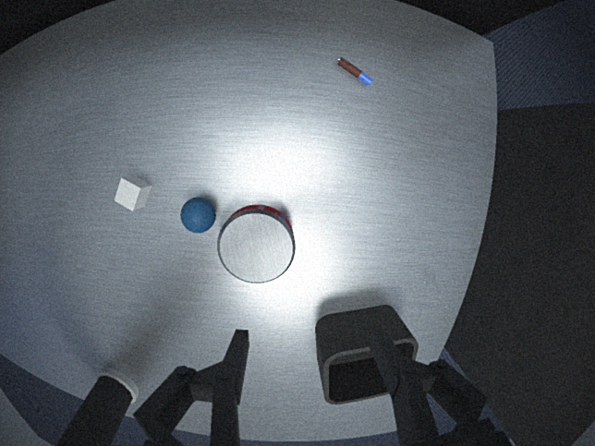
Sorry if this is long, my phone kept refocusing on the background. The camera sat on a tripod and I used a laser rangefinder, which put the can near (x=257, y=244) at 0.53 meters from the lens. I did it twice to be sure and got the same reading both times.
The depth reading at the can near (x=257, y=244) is 0.53 meters.
